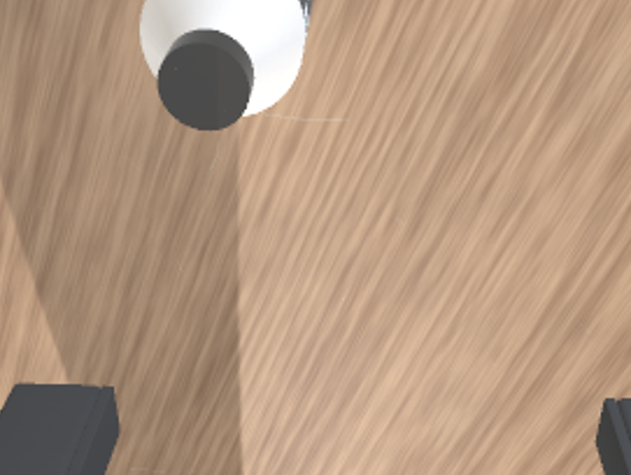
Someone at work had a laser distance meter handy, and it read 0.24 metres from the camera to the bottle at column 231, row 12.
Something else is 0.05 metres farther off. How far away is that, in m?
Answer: 0.29 metres
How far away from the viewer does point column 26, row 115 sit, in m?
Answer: 0.355 metres
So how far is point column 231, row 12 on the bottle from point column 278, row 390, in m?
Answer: 0.217 metres
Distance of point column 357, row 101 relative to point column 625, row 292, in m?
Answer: 0.139 metres
